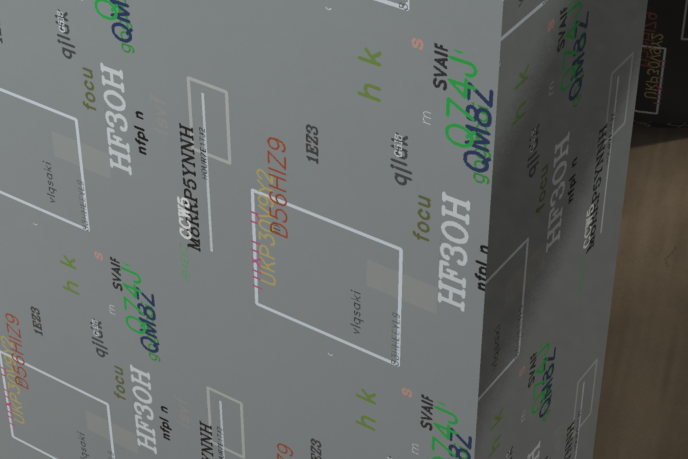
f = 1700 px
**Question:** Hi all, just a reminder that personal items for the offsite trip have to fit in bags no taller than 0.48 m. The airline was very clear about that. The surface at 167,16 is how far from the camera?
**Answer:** 0.318 m.

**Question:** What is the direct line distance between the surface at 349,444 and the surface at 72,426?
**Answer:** 0.089 m.

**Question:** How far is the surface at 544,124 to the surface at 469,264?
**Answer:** 0.029 m.

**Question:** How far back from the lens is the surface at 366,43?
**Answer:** 0.293 m.

